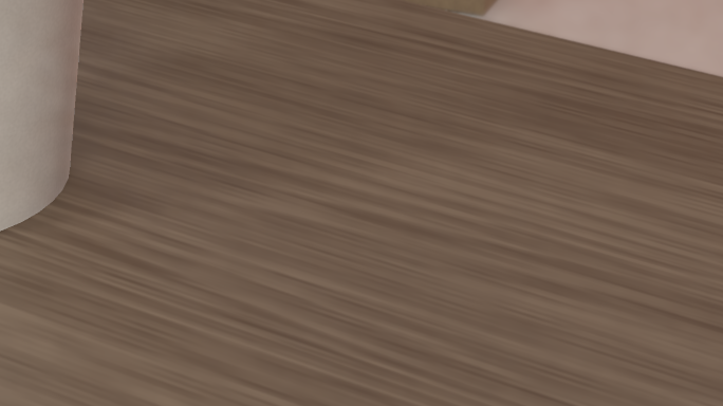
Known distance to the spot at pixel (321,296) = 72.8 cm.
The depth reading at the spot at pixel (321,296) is 72.8 cm.
